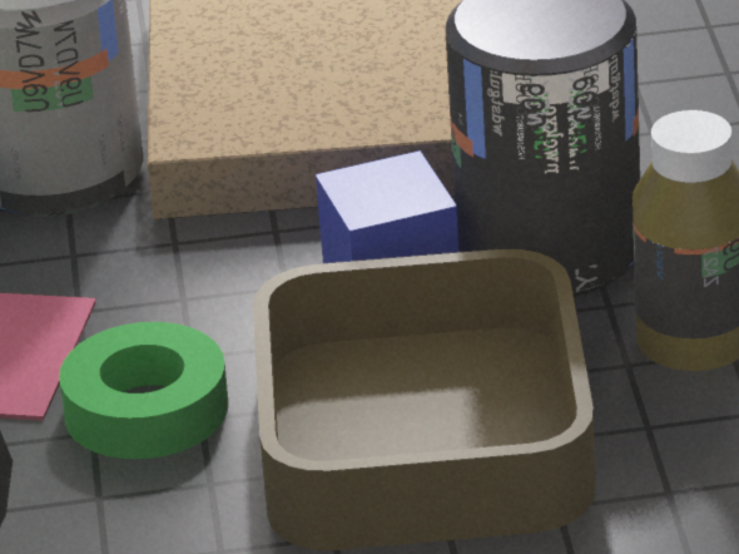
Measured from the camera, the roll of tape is 1.38 m away.
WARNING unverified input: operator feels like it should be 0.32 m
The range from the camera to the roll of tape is 1.38 m.
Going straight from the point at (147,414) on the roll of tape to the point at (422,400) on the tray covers 0.1 m.
